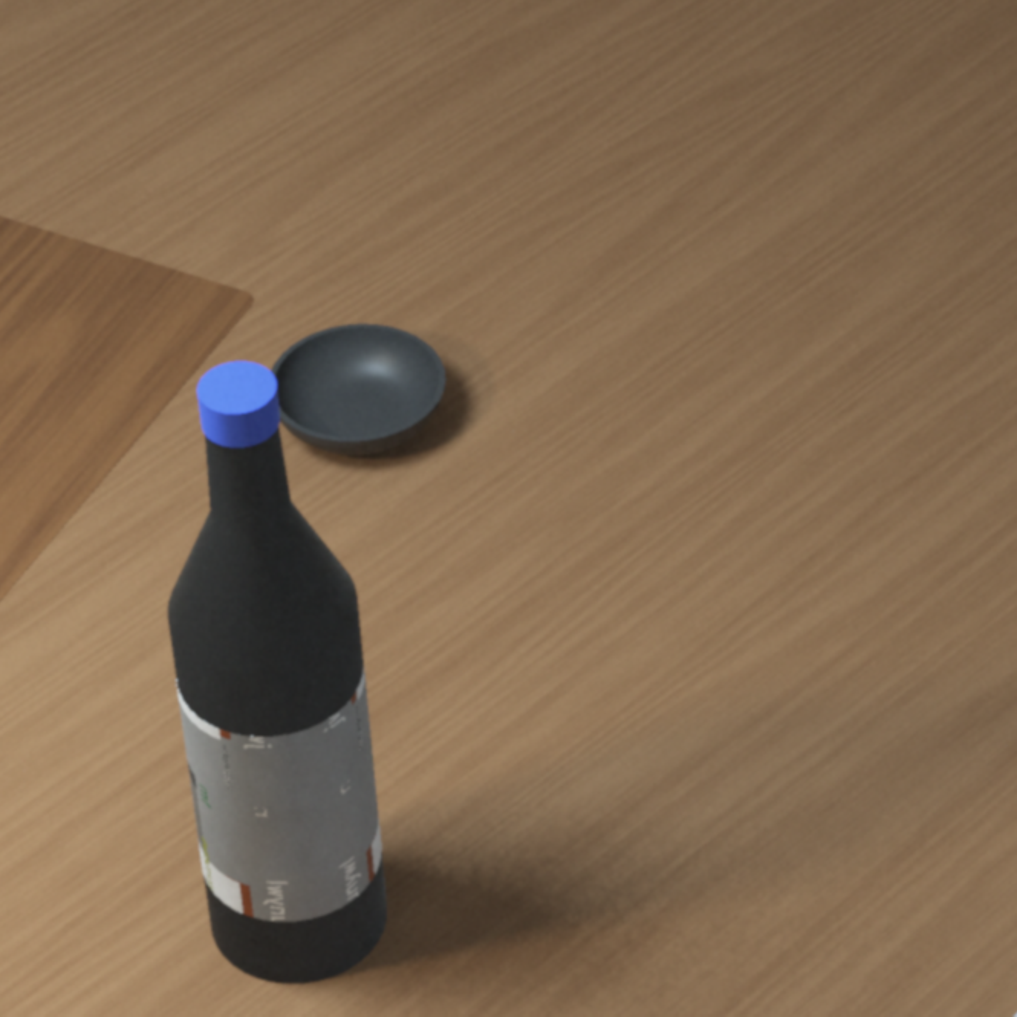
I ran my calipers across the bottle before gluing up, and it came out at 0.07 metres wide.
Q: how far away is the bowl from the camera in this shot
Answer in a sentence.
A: The z-distance from the camera to the bowl is 1.86 metres.
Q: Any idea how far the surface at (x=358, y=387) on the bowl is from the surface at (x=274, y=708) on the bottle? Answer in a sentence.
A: The distance from the surface at (x=358, y=387) on the bowl to the surface at (x=274, y=708) on the bottle is 0.39 metres.
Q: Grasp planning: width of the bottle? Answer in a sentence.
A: The physical width of the bottle comes out to 0.07 metres.
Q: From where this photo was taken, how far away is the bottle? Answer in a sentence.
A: The z-distance from the camera to the bottle is 1.49 metres.
